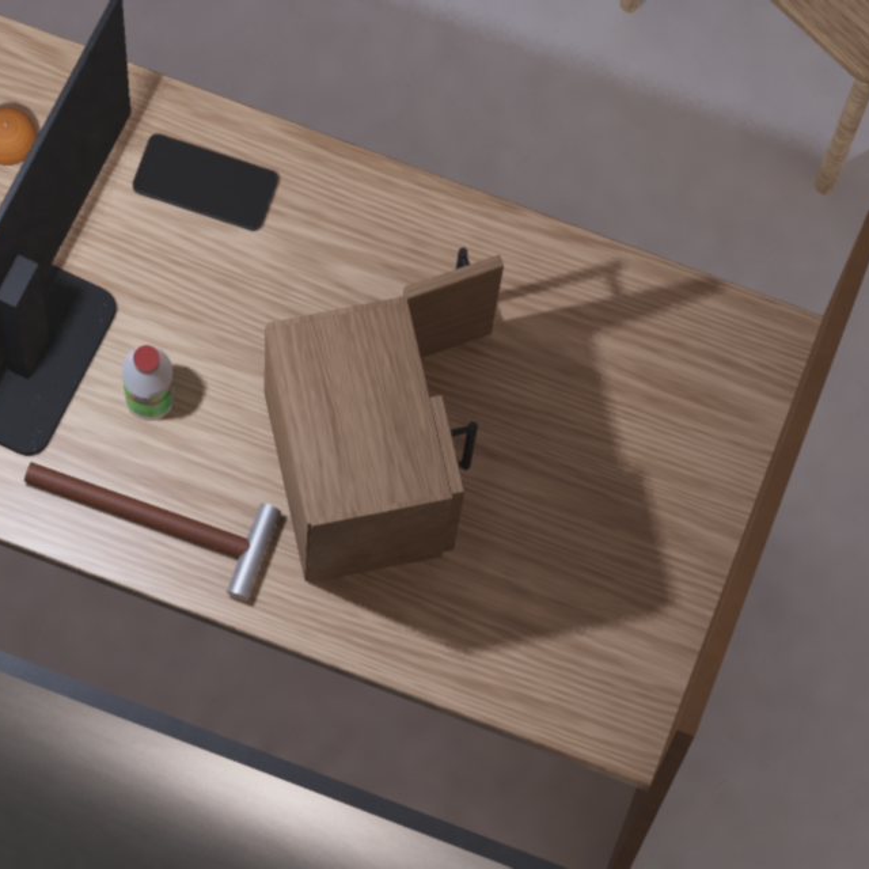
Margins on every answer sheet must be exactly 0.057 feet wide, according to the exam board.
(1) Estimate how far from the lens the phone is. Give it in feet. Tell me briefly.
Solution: It's 16 feet away.
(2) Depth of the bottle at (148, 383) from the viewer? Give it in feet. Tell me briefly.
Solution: It's about 15.4 feet away.
